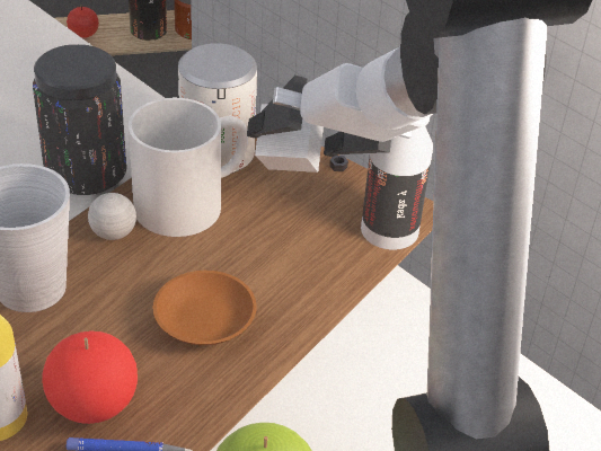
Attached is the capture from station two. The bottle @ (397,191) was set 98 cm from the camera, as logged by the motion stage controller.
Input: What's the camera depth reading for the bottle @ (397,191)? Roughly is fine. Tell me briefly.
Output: The stated value is 98 cm.
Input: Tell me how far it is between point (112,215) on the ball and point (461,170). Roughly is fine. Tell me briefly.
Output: 50 cm
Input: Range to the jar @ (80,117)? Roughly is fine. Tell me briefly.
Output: The depth is 100 cm.
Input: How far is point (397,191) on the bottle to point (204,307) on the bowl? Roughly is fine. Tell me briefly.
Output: It comes to 20 cm.
